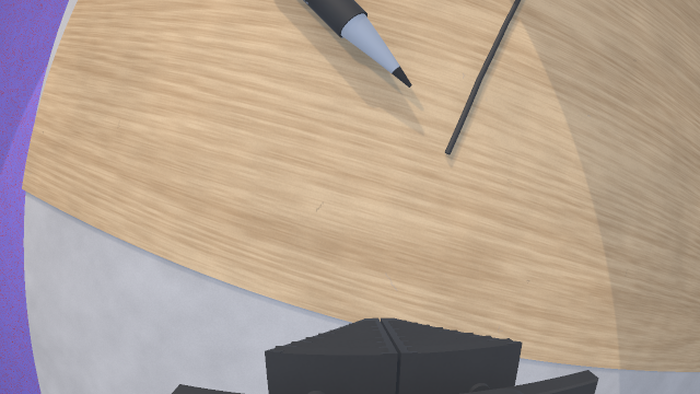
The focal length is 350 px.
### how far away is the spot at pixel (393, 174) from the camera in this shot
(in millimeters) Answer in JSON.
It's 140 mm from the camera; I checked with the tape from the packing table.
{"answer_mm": 140}

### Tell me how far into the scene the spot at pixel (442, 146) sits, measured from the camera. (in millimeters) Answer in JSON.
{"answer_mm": 139}

